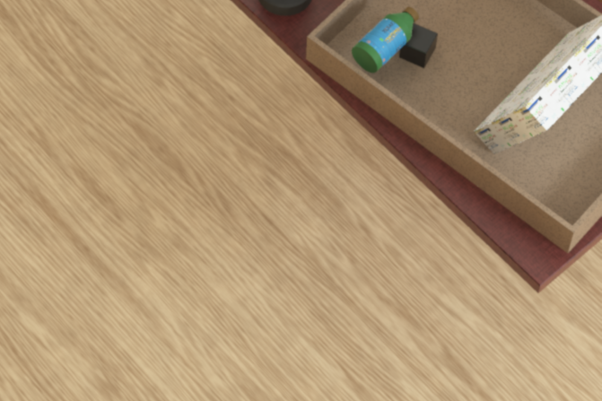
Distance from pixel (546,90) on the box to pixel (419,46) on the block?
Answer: around 0.31 m
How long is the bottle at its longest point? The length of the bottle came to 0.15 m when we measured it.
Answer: 0.15 m
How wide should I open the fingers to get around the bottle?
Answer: around 0.06 m
